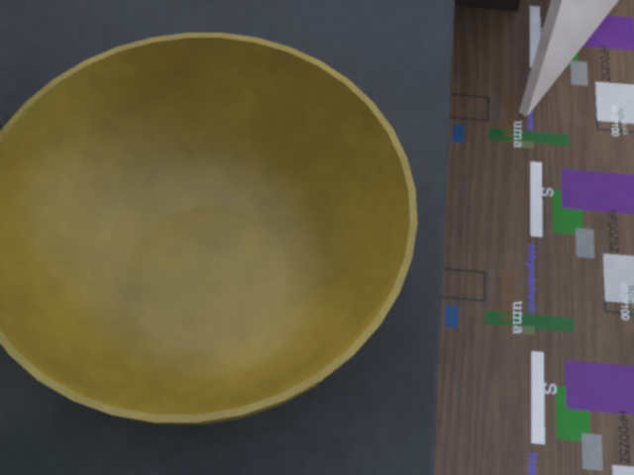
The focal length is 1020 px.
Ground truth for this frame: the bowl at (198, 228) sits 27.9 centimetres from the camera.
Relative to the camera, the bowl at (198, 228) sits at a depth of 27.9 centimetres.
